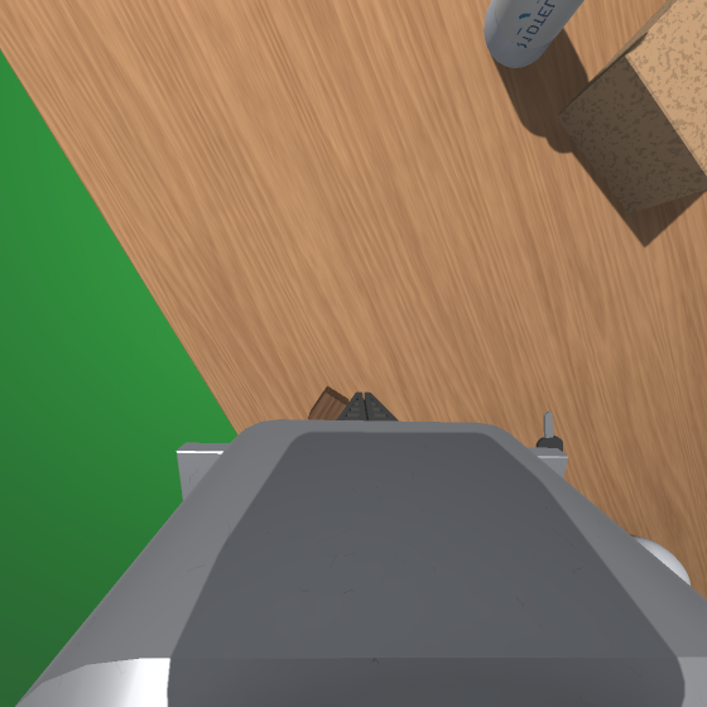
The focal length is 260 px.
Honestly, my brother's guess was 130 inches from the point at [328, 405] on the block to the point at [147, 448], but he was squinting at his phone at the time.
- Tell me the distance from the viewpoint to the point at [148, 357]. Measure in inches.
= 46.2
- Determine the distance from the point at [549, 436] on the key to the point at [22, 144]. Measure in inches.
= 74.1
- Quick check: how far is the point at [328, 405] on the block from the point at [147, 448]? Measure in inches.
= 58.6
